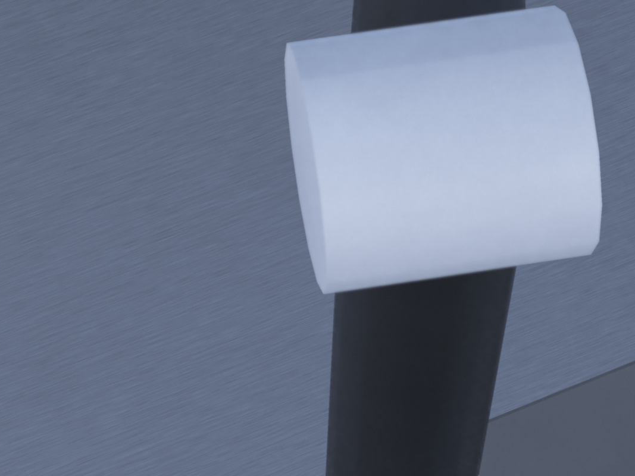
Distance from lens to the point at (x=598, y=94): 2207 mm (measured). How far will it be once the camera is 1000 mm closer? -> 1207 mm
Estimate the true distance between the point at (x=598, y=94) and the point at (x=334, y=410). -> About 1434 mm
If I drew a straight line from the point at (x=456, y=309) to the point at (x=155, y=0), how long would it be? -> About 1561 mm
